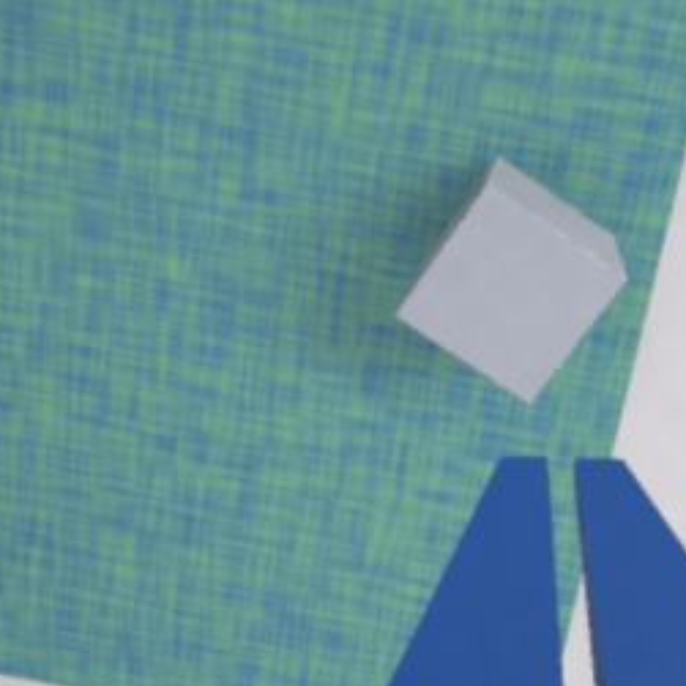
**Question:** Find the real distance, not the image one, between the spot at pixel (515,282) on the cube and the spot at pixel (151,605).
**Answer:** 245mm.

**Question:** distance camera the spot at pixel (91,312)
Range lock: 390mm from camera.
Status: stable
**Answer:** 390mm.

